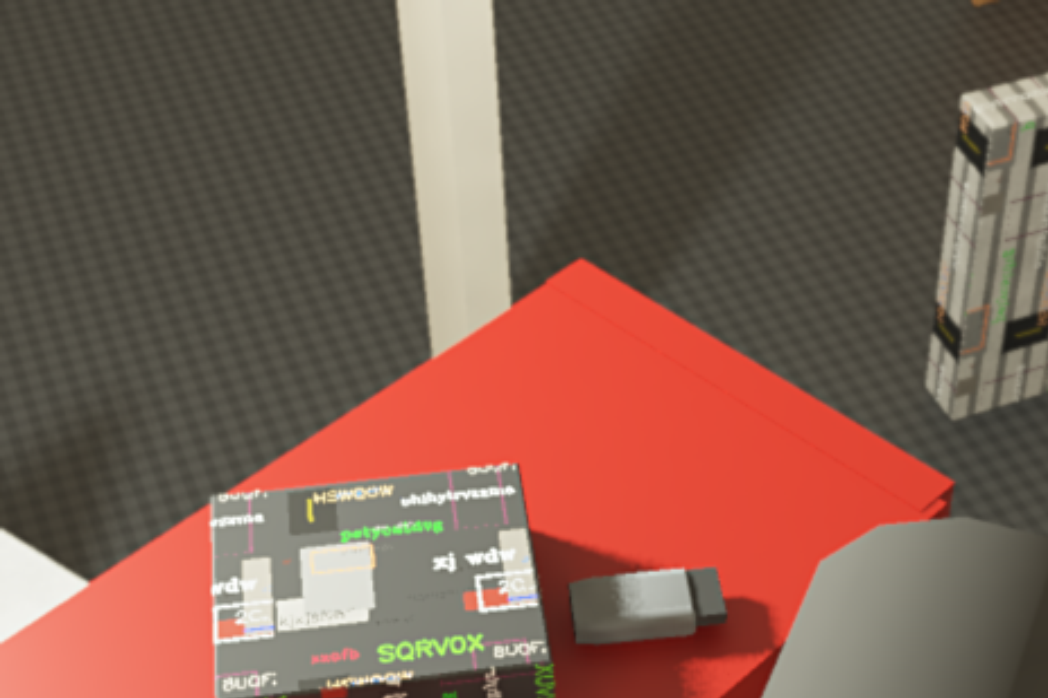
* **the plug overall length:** 4.2 cm
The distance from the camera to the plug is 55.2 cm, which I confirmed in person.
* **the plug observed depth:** 55.2 cm
